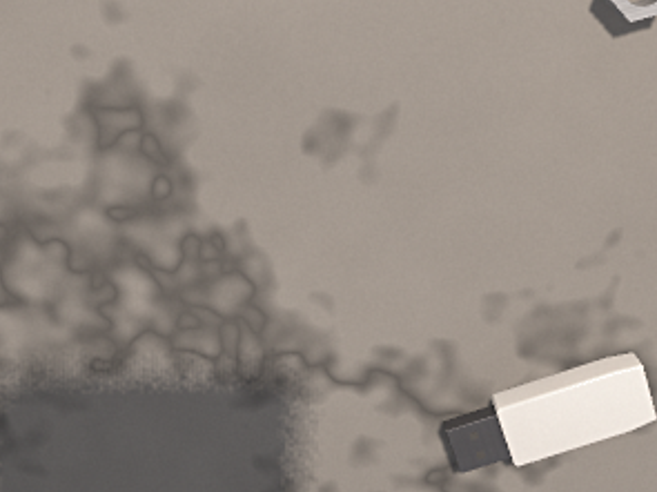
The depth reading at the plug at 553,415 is 21 cm.
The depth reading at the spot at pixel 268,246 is 20 cm.
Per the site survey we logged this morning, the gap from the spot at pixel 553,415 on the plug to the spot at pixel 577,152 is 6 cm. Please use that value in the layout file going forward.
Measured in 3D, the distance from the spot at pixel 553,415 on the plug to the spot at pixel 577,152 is 6 cm.
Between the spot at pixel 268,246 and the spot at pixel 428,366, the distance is 5 cm.
